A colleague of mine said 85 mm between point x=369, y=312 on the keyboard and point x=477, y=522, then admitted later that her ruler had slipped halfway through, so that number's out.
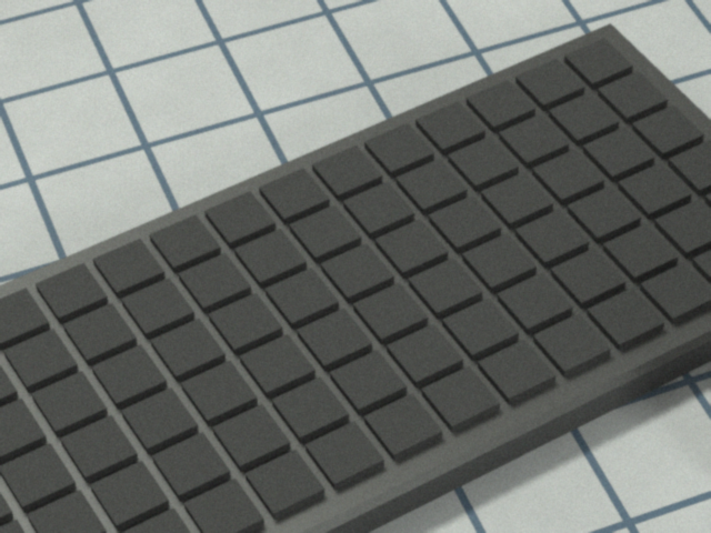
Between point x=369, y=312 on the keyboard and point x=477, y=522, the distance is 72 mm.
